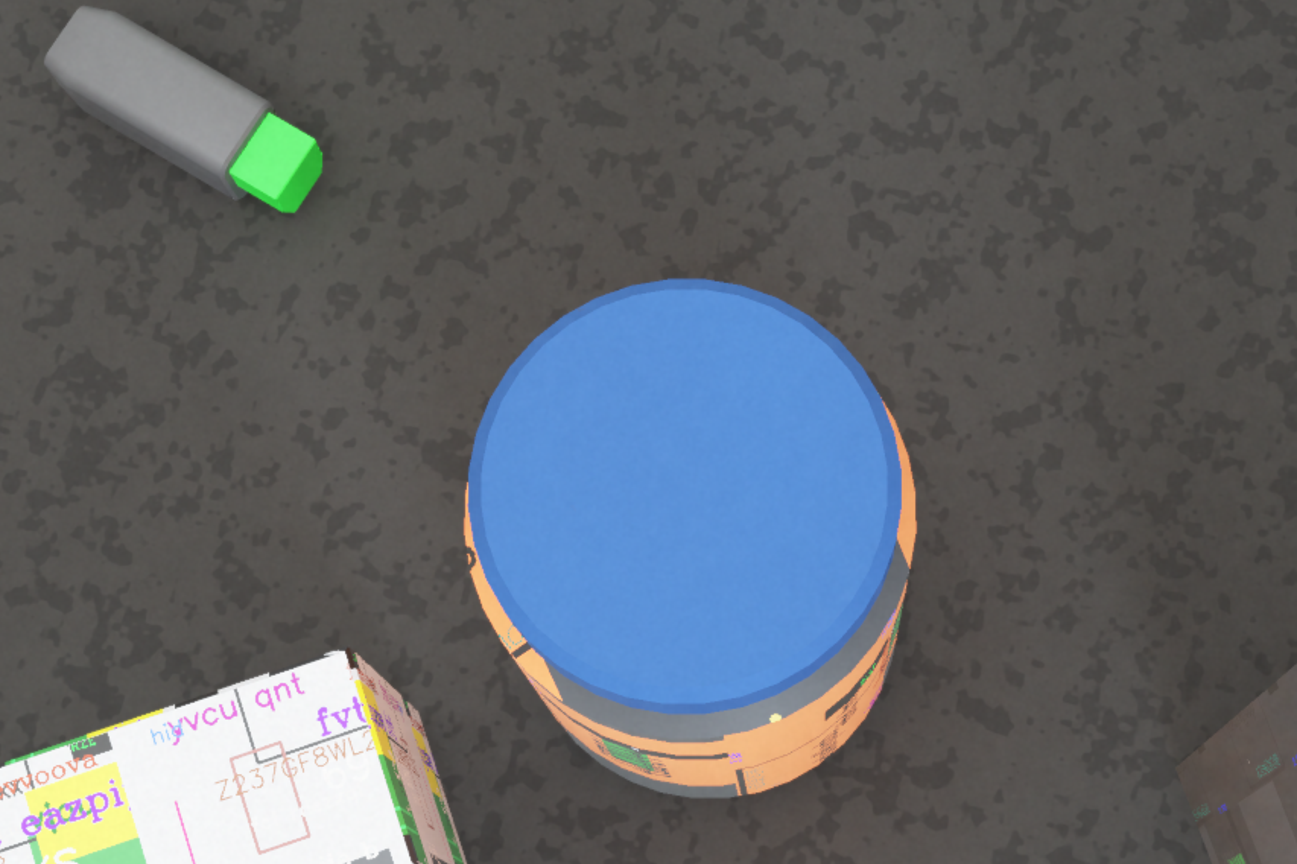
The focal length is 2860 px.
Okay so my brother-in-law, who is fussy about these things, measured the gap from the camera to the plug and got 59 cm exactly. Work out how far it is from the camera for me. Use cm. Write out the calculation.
Distance ≈ 59.0 cm (as stated)
There's nothing to calculate: the depth is 59.0 cm.
